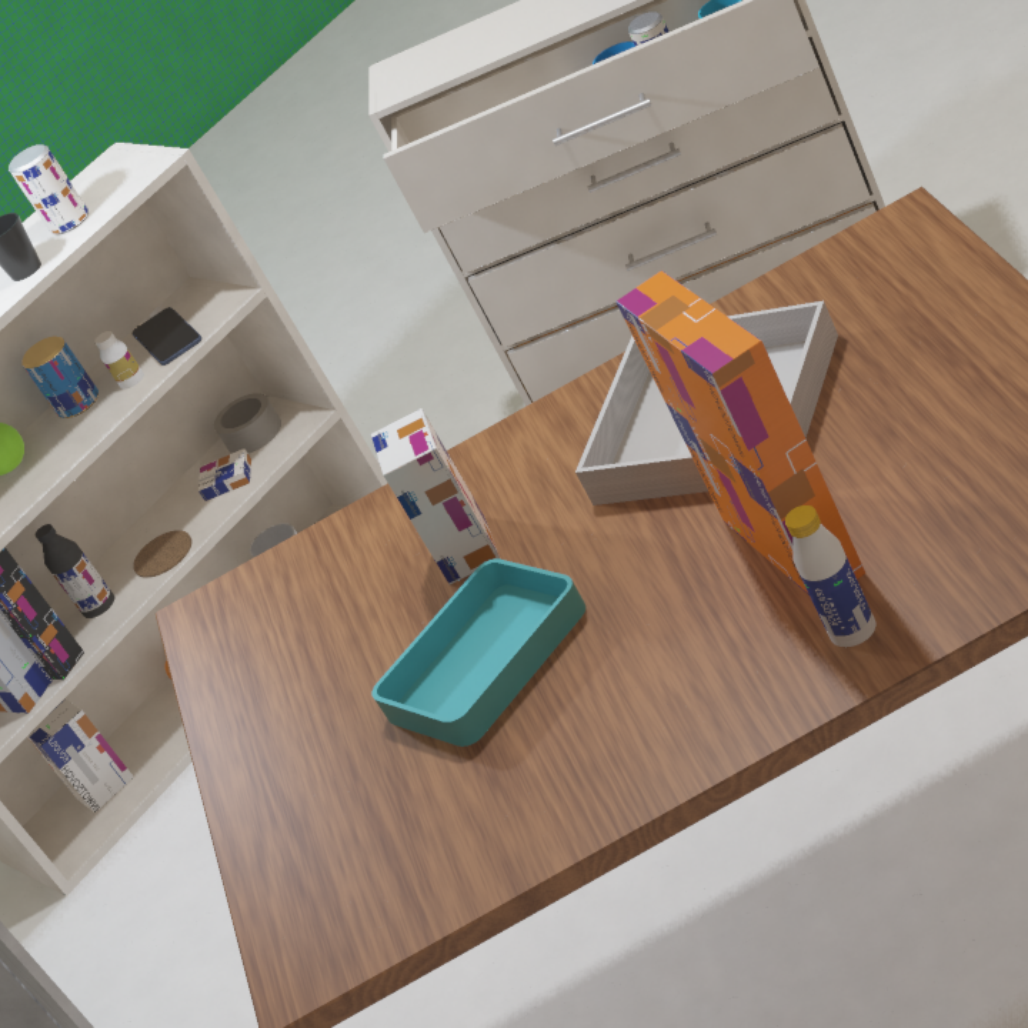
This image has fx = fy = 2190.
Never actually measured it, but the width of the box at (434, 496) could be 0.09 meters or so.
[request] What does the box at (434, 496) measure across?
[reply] The box at (434, 496) measures 0.07 meters across.
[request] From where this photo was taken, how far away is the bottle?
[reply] Along the camera's viewing axis, the bottle is 2.02 meters out.
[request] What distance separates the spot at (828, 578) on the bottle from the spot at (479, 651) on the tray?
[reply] The vector from the spot at (828, 578) on the bottle to the spot at (479, 651) on the tray has a length of 0.44 meters.
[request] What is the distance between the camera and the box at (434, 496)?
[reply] In camera coordinates, the box at (434, 496) has a depth of 2.34 meters.
